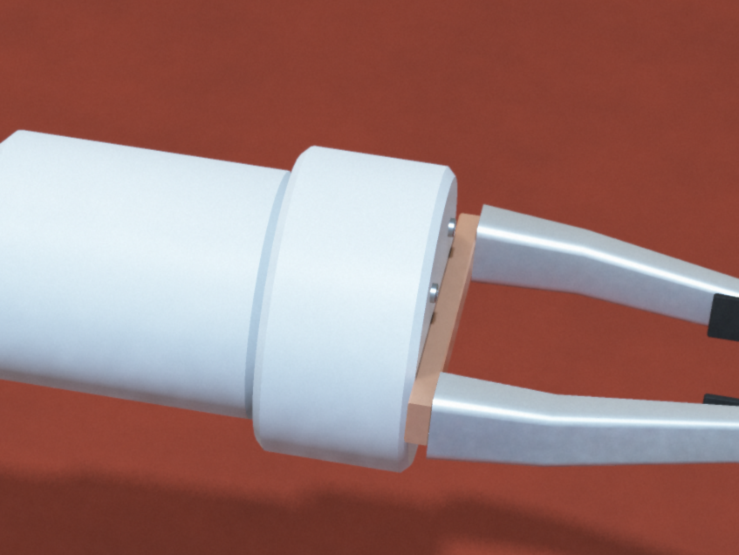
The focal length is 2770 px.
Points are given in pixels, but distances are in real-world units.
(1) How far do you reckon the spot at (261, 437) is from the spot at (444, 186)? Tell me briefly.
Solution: About 7.7 cm.
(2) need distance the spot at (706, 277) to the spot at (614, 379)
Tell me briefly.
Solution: Just about 31.3 cm.
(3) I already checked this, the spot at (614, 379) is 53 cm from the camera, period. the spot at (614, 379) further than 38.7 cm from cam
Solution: yes
